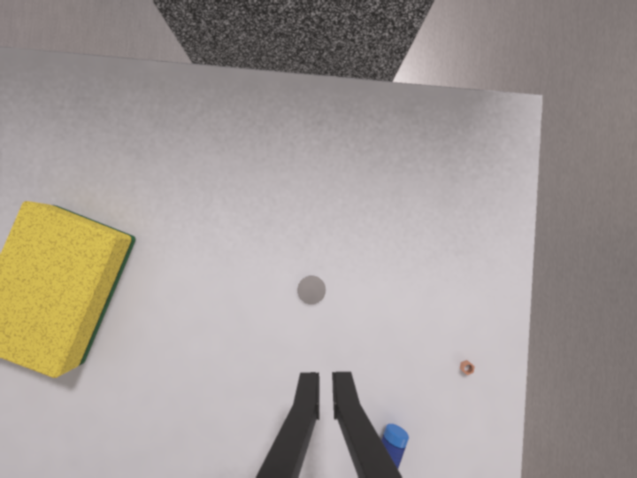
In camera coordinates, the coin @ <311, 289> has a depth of 25.4 cm.
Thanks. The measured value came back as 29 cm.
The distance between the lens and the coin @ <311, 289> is 29 cm.
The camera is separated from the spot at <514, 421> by 29.6 cm.
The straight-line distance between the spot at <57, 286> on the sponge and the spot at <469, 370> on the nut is 36.6 cm.
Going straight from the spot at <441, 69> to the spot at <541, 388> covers 122.7 cm.
